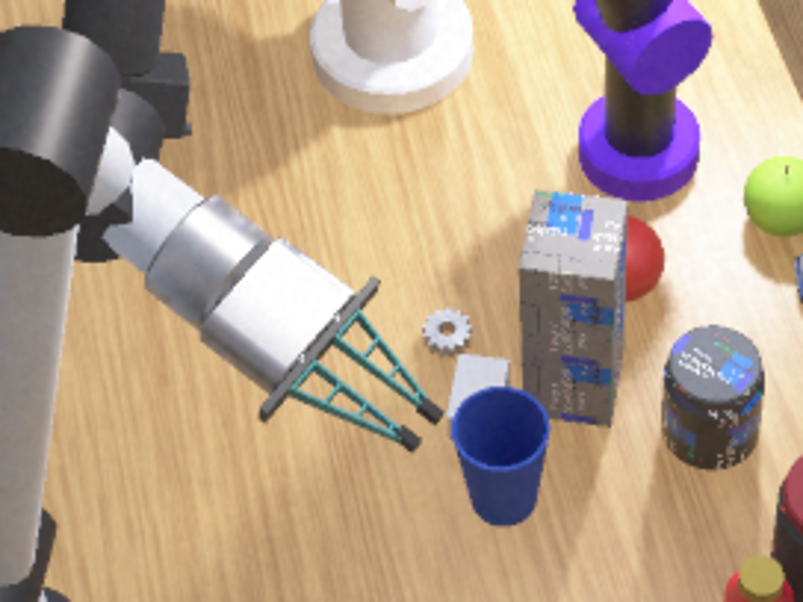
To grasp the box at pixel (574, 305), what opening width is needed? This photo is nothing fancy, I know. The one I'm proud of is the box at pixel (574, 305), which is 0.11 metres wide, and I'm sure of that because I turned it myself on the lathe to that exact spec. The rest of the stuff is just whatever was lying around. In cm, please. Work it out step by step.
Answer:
Actual size ≈ 11.0 cm (as stated)
No estimate is needed, so the answer is 11.0 cm.
